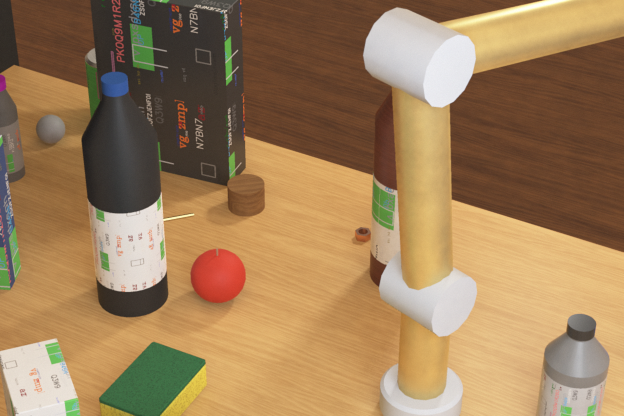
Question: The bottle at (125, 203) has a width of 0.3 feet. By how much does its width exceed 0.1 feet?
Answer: 0.2 feet

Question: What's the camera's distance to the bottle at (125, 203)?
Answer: around 5.4 feet

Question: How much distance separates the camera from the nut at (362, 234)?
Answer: around 6.2 feet

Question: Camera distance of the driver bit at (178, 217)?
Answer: around 6.4 feet

